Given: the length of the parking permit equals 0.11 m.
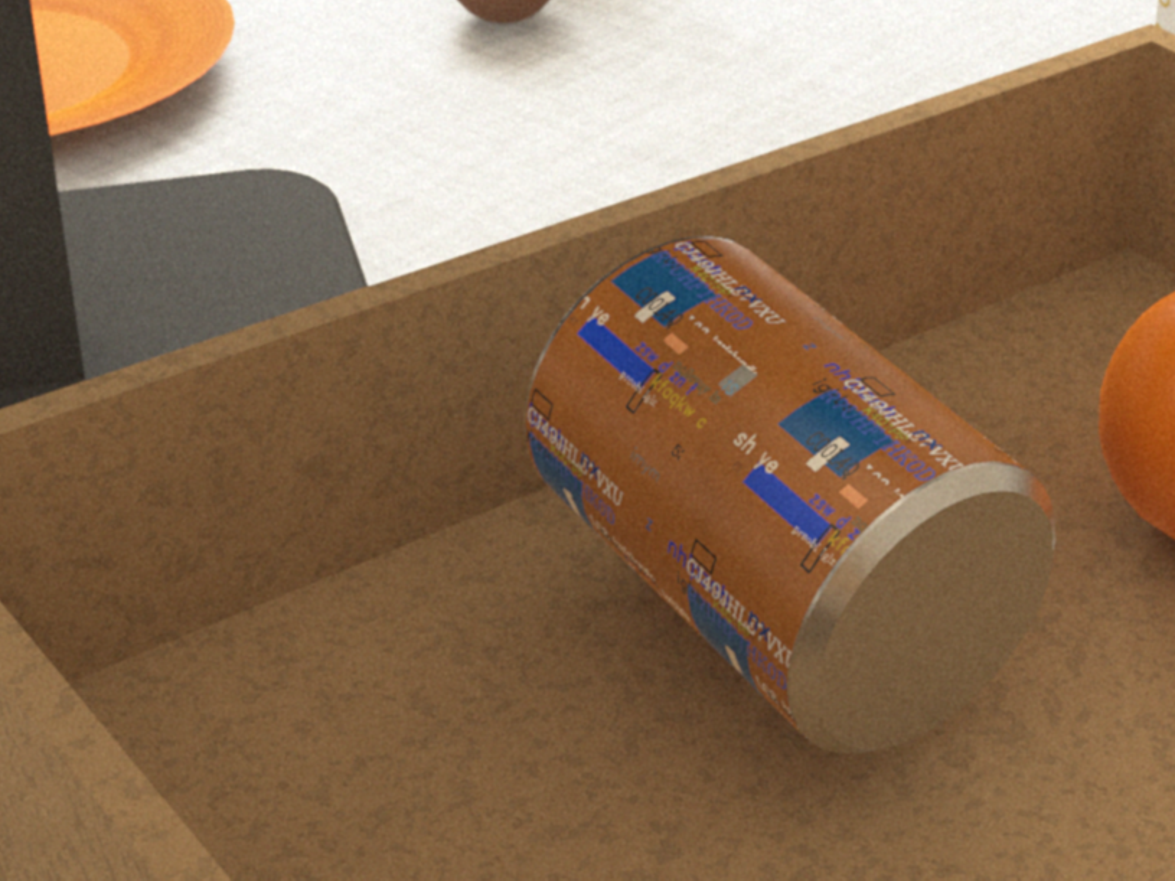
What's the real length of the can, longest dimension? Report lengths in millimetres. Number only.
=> 126
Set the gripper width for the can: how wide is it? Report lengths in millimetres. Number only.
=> 71
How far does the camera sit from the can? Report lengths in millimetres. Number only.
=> 498
